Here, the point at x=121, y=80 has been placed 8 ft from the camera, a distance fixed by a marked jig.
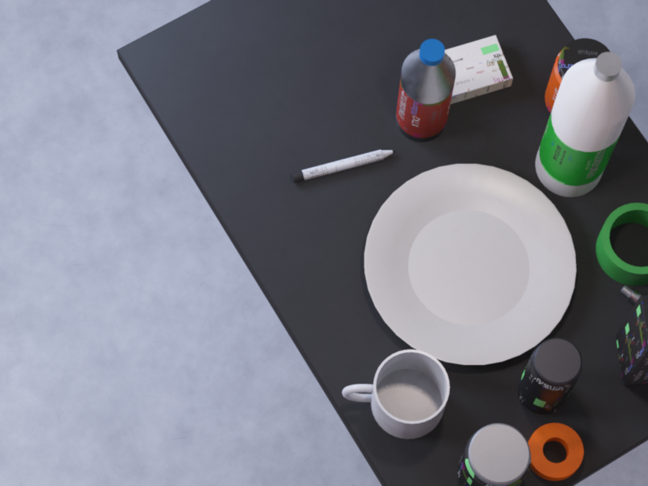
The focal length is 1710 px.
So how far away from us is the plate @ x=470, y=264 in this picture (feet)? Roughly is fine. approx. 5 ft
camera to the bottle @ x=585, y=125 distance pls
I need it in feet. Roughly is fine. approx. 5 ft
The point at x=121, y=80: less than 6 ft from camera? no
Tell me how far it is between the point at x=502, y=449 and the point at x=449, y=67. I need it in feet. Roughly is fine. approx. 1 ft
